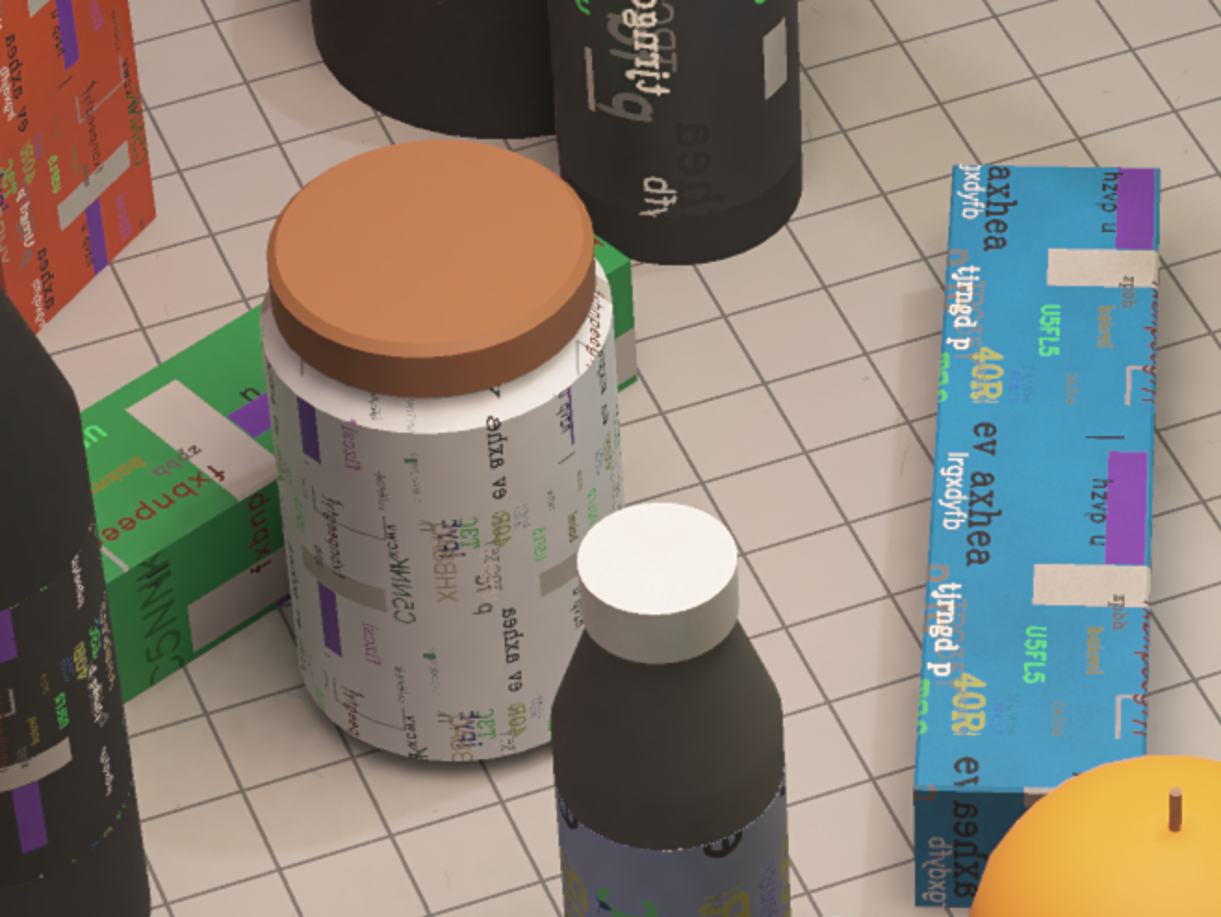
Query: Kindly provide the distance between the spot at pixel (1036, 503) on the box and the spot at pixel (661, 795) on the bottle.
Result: 0.172 m
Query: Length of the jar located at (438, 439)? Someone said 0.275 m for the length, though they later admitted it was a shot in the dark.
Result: 0.132 m
